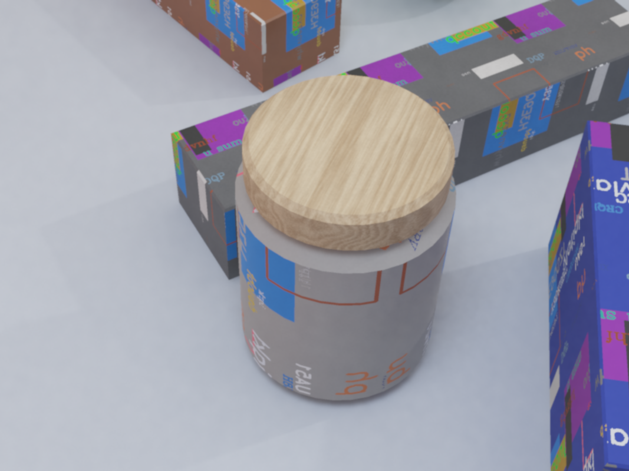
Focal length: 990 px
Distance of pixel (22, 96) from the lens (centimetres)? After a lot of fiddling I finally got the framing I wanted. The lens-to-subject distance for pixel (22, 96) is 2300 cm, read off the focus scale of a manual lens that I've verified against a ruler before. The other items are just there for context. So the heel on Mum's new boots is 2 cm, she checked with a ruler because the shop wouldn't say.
2300 cm can't be right. It looks like about 44.1 cm.
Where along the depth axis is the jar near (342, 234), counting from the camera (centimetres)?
Estimated at 27.4 cm.
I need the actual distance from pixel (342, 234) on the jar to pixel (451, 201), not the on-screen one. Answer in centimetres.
Just about 4.4 cm.
